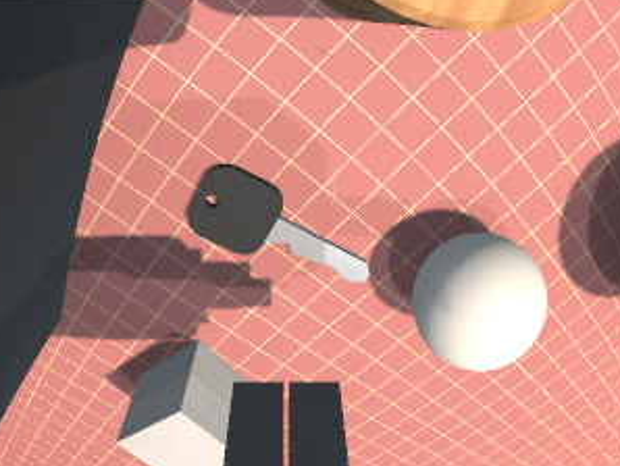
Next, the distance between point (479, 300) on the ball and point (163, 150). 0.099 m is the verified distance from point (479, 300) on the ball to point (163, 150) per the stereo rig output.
0.099 m.
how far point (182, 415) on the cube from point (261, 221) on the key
About 0.067 m.
